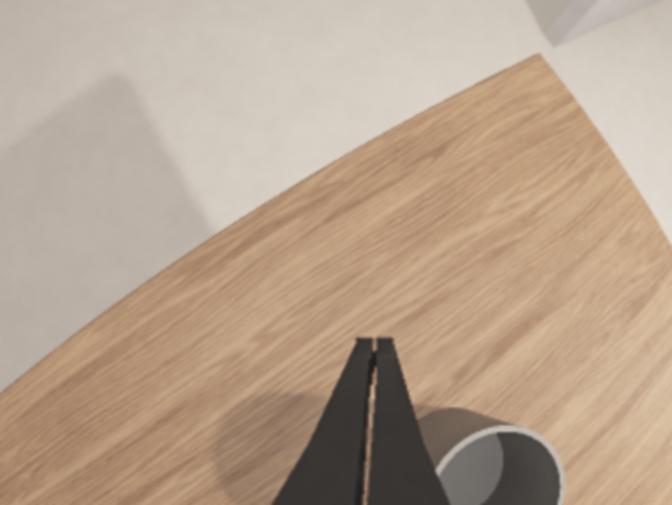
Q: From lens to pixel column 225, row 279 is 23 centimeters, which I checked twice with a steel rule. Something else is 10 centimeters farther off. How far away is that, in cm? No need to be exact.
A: It works out to 33 centimeters.
